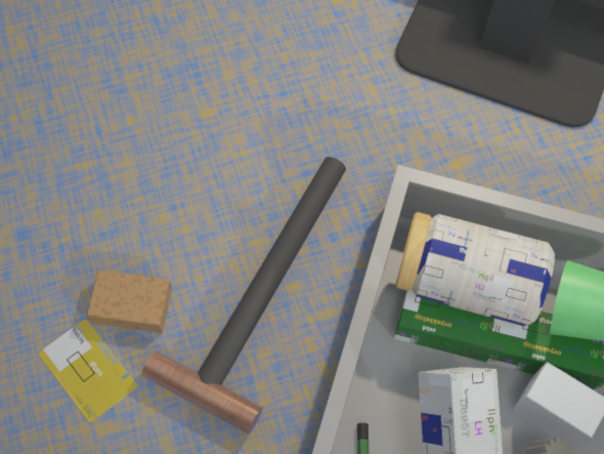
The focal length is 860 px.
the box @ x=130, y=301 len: 2.8 inches.
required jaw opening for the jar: 2.9 inches.
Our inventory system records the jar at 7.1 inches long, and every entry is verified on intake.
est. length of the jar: 7.1 inches.
